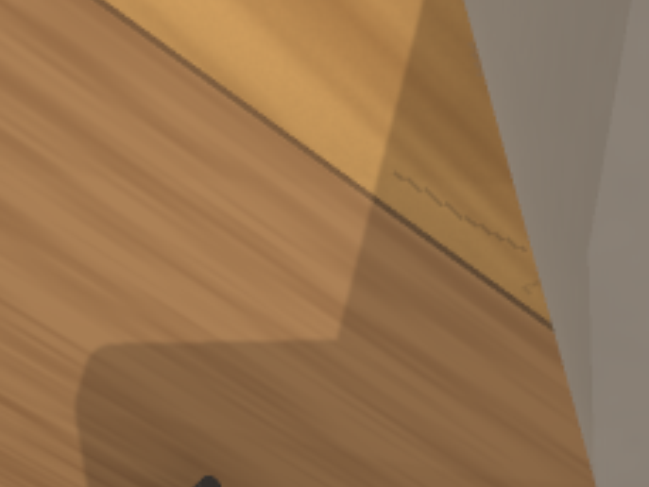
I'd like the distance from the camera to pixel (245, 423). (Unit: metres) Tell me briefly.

About 0.12 m from the camera.

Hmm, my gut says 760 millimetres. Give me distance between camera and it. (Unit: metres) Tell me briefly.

Roughly 0.12 m.

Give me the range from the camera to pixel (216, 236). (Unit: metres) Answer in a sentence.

It's roughly 0.106 m from the lens.

